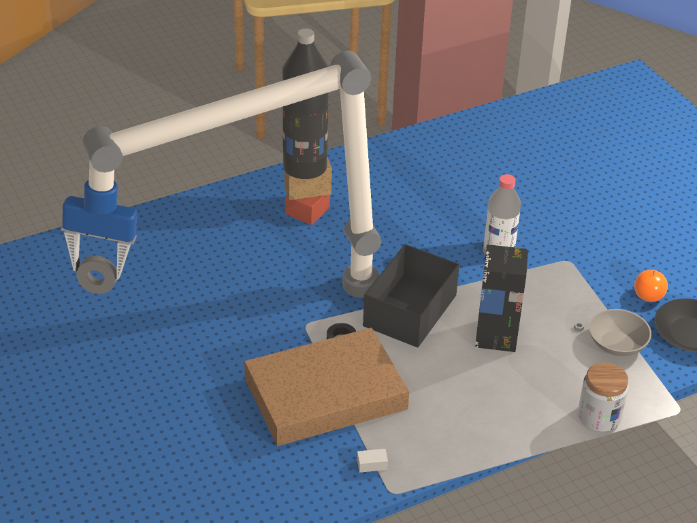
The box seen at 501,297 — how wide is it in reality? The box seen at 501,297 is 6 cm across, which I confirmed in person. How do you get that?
Physical size = 6.0 cm, as given
There's nothing to calculate: the width is 6.0 cm.
